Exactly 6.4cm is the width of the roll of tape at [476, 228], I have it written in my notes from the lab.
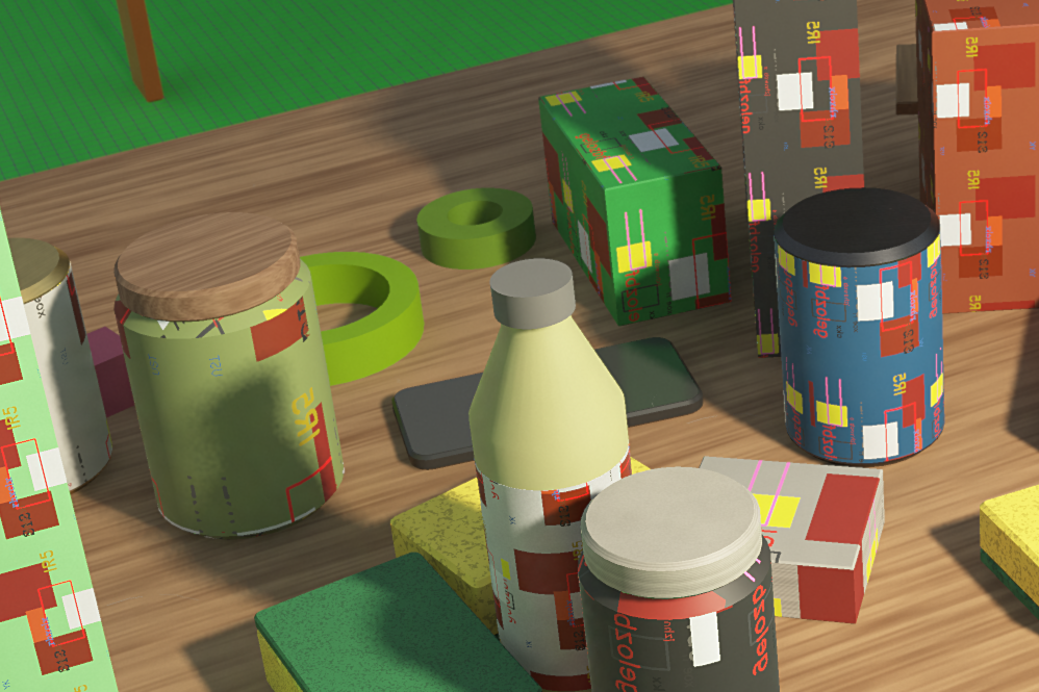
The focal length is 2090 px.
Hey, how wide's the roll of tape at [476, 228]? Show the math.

Real span ≈ 6.4 cm (your figure)
There's nothing to calculate: the width is 6.4 cm.
